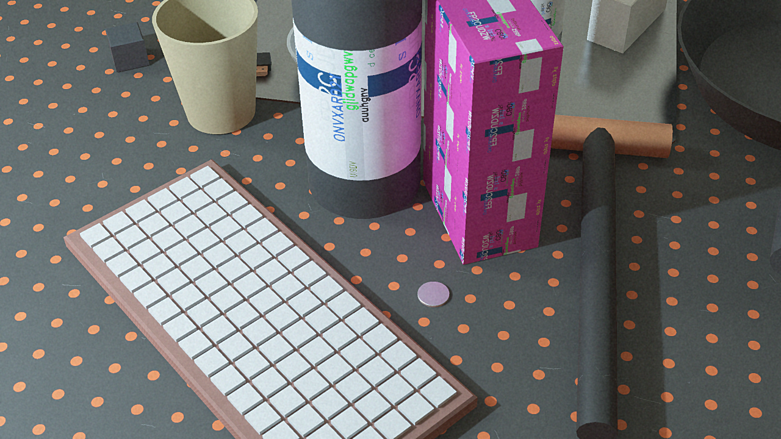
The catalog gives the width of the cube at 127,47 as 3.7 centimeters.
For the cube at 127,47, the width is 3.7 centimeters.
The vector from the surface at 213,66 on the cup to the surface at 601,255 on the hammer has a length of 40.4 centimeters.
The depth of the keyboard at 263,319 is 86.4 centimeters.
